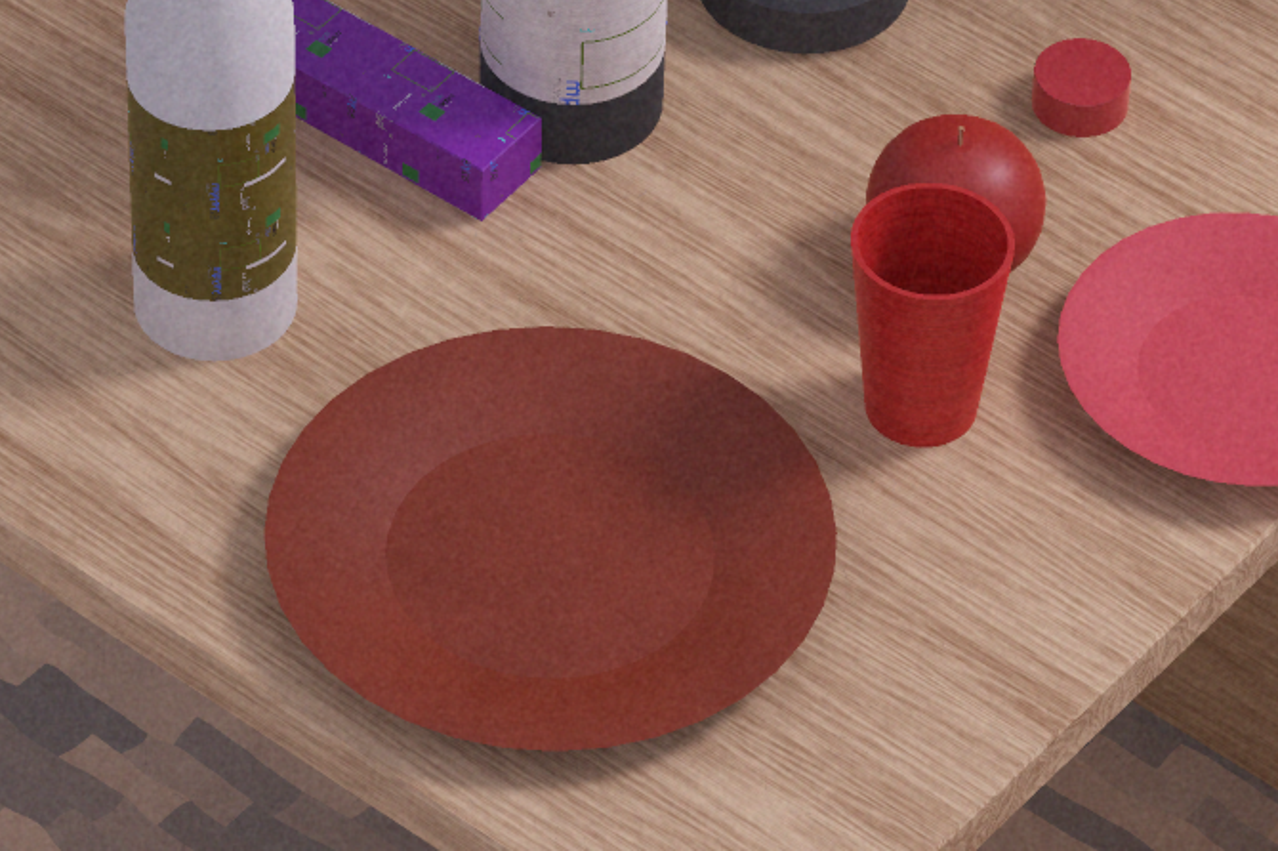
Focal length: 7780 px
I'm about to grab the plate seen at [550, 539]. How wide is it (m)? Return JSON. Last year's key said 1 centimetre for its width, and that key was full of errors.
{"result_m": 0.26}

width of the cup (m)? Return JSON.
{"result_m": 0.06}

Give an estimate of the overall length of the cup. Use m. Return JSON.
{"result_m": 0.12}

